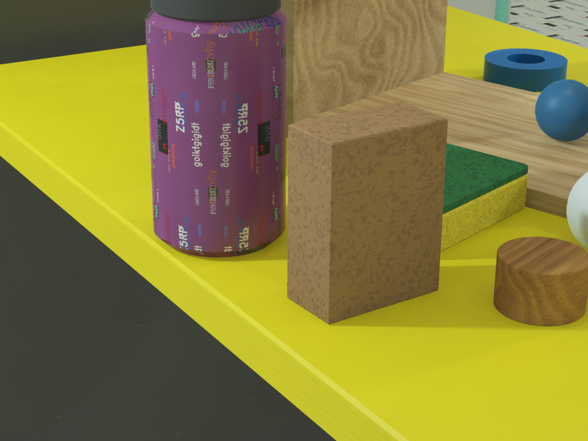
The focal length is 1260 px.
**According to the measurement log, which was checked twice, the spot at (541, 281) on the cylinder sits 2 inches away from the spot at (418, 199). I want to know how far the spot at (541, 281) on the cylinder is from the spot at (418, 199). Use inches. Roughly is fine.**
2 inches

